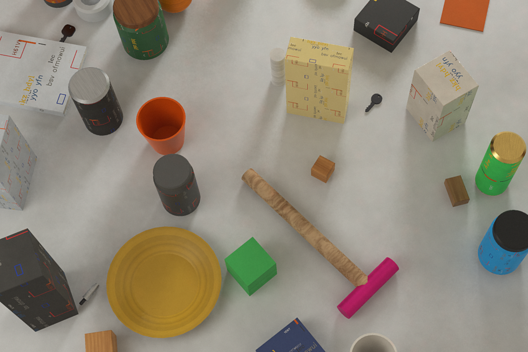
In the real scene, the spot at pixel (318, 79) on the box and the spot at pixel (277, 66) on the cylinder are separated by 0.4 feet, point to point.
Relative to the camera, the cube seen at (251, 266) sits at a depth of 4.4 feet.
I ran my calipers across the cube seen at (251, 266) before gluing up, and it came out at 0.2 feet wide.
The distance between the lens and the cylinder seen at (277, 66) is 4.6 feet.
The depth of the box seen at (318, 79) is 4.3 feet.
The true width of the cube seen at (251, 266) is 0.2 feet.
